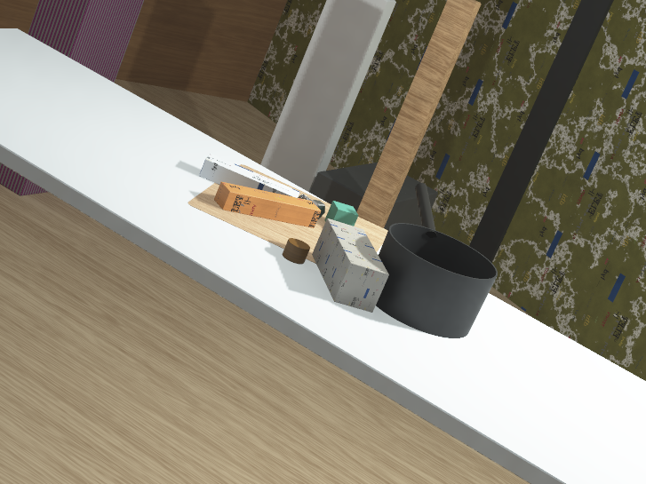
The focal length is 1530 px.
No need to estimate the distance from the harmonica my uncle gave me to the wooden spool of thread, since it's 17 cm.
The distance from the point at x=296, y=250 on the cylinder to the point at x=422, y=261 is 23 cm.
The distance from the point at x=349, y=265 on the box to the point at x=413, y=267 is 11 cm.
